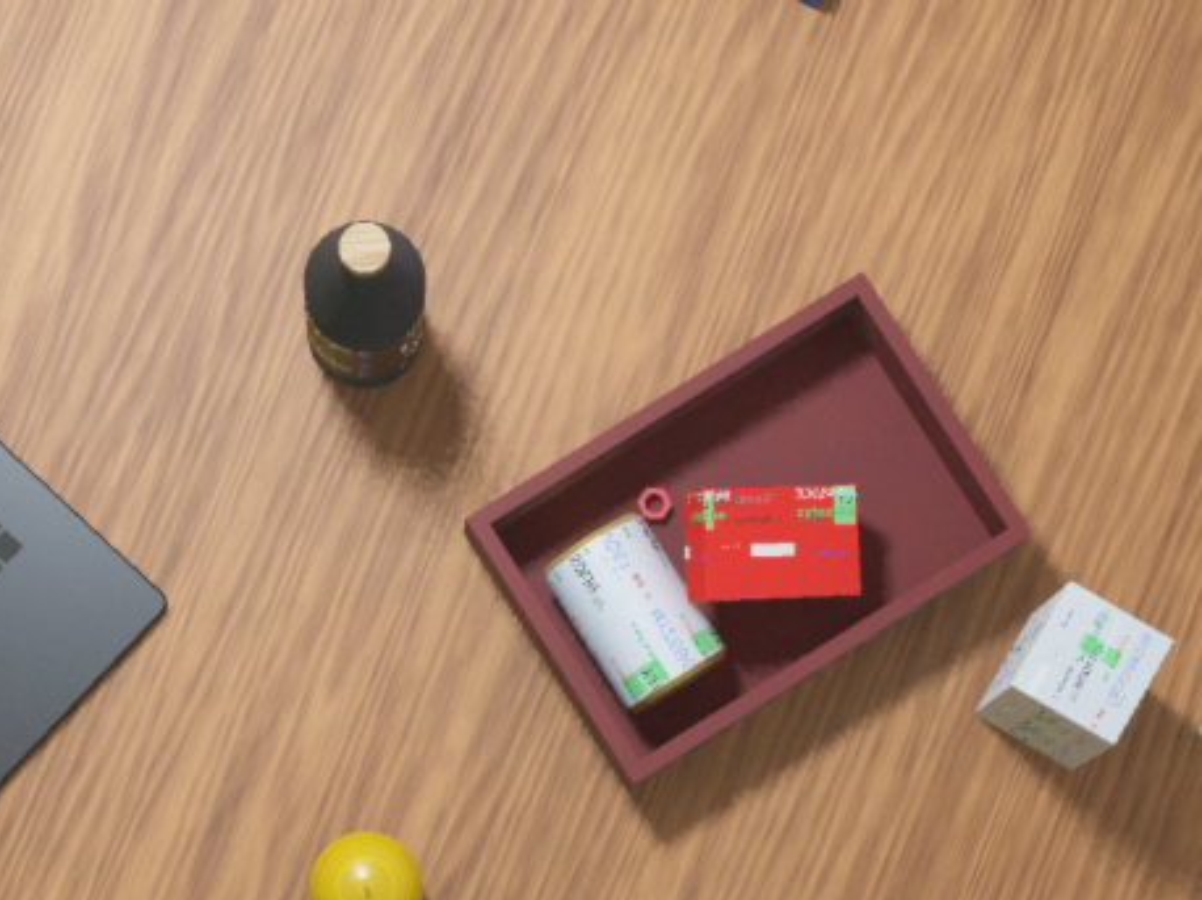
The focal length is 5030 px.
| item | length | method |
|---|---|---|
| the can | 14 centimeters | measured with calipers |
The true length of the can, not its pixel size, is 14 centimeters.
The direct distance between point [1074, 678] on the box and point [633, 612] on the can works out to 37 centimeters.
